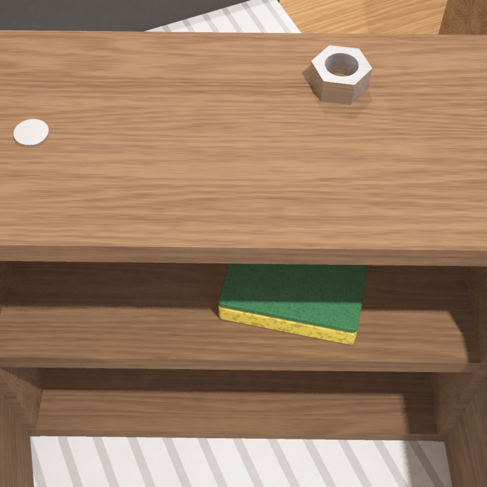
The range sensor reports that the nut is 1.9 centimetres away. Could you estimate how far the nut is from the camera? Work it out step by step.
1.9 centimetres can't be right, so I'll go by the picture.
True size ≈ 3.6 cm
Edges: (310, 71), (369, 78)
Size in pixels = √((369 − 310)² + (78 − 71)²) = 59 px
Focal length ≈ 760 px
Depth = focal length × true size ÷ size in pixels = 760 × 3.6 ÷ 59 = 46.4 cm
